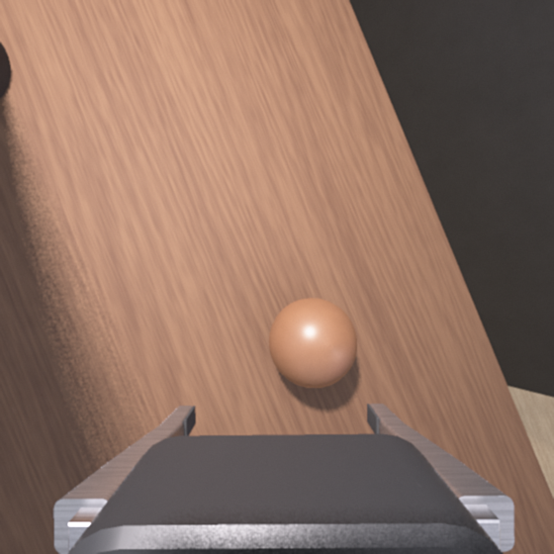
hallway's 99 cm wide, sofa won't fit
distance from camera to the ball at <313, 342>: 19 cm
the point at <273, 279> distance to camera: 26 cm
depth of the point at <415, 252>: 30 cm
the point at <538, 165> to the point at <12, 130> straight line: 68 cm
